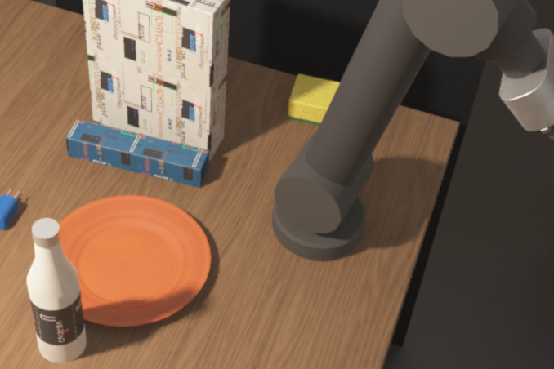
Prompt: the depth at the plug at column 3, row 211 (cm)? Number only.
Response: 143.4

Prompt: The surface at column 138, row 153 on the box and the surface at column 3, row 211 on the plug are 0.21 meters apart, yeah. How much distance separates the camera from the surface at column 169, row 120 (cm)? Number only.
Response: 153.8

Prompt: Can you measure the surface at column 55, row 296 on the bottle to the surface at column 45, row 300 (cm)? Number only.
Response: 1.3

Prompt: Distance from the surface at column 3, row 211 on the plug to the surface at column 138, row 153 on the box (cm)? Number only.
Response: 21

